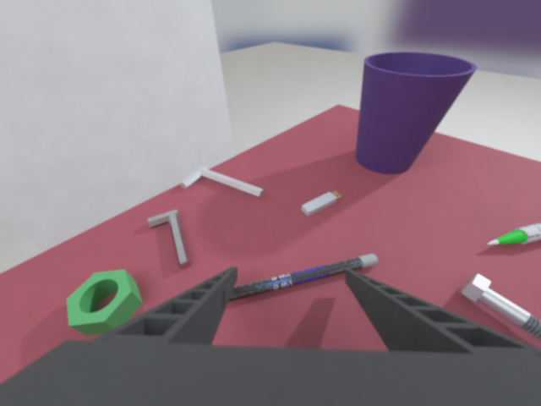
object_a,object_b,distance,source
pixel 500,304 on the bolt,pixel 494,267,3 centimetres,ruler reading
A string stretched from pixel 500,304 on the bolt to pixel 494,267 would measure 3 centimetres.
